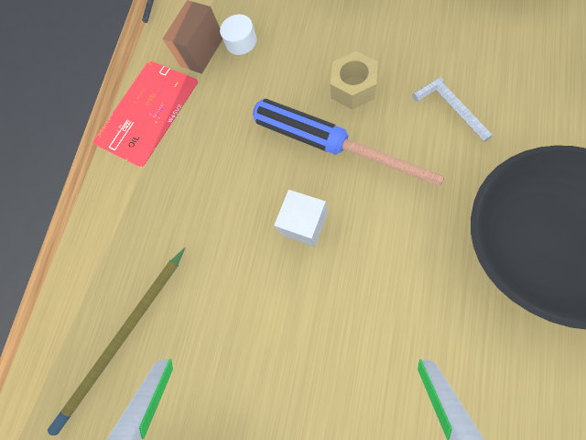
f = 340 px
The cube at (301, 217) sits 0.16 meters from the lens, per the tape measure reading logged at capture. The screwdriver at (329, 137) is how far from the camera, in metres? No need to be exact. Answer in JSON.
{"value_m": 0.17}
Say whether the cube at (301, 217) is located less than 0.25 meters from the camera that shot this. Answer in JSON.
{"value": true}
